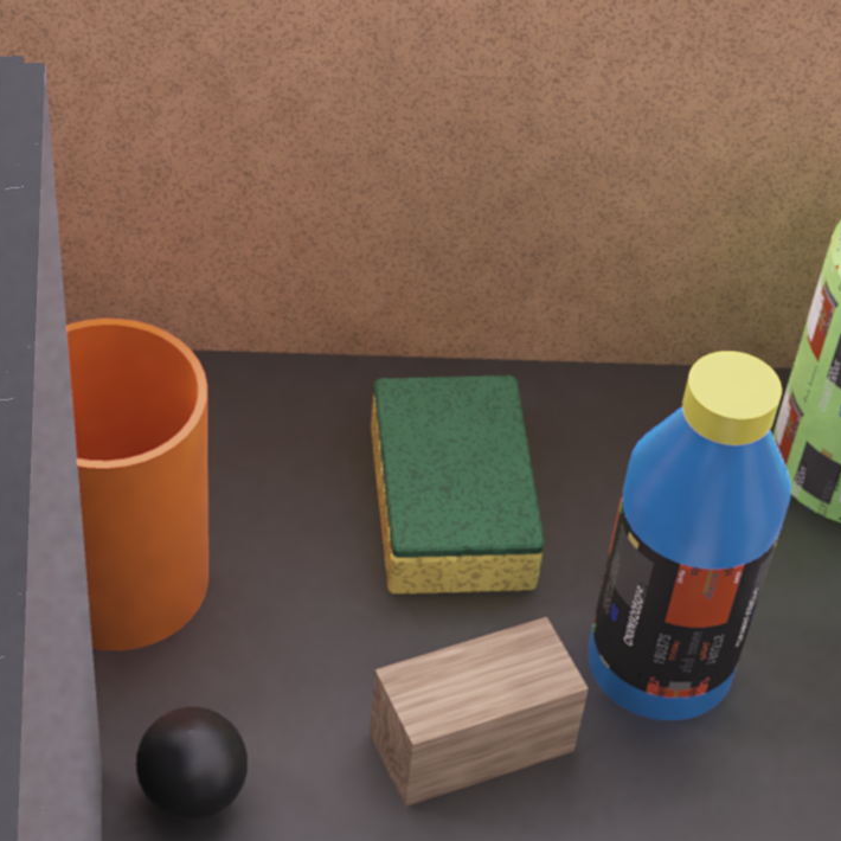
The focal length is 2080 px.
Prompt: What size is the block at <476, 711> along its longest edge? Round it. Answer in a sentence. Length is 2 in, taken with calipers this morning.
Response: The span of the block at <476, 711> along its longest direction is 2 in.

